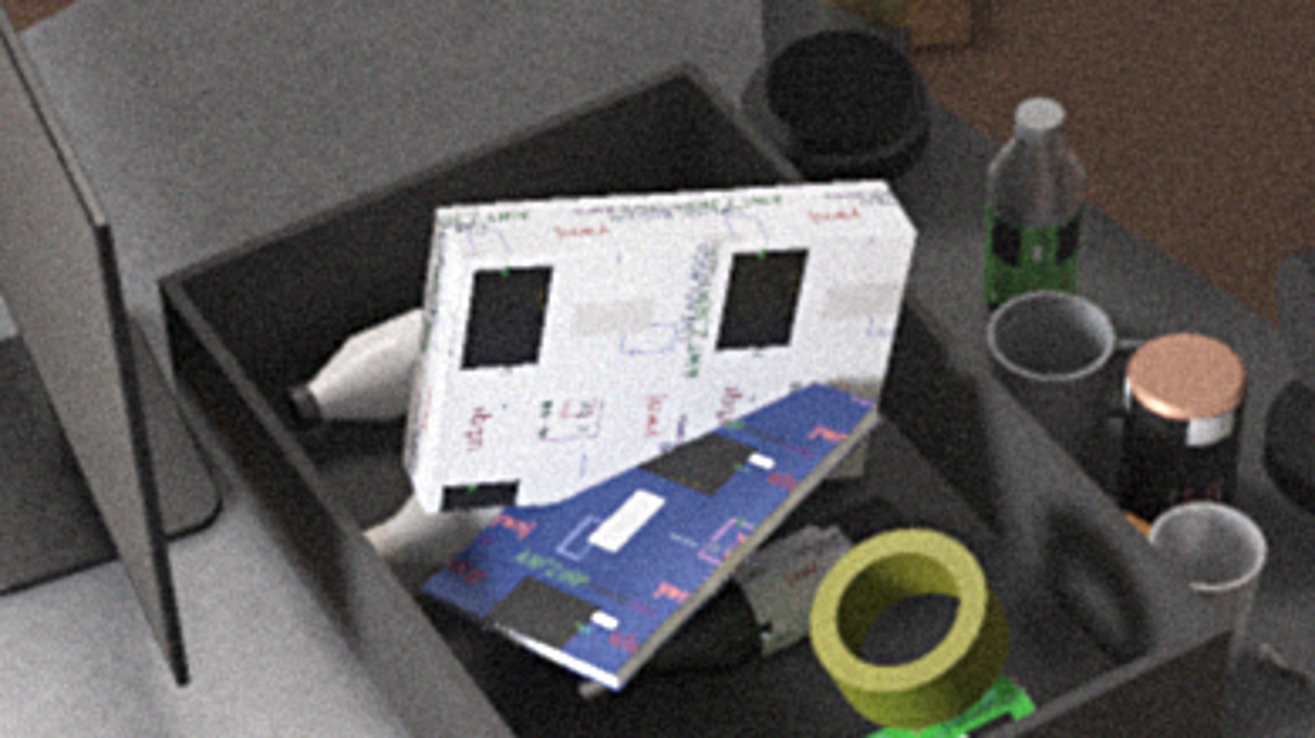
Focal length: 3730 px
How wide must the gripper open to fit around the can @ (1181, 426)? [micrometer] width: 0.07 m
0.07 m.

